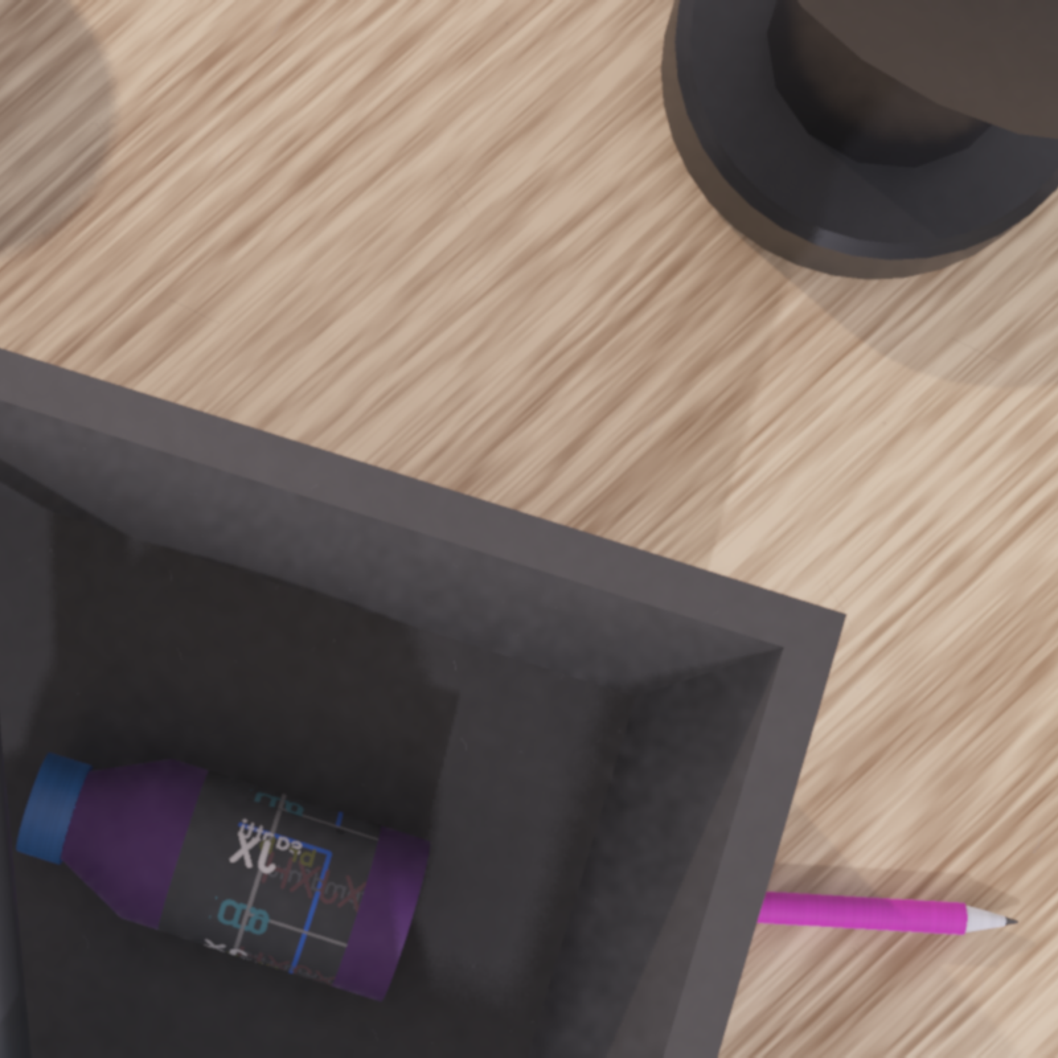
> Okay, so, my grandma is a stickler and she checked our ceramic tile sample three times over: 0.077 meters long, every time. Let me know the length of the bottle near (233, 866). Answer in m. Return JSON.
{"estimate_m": 0.113}
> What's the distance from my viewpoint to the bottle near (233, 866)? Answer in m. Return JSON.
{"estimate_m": 0.688}
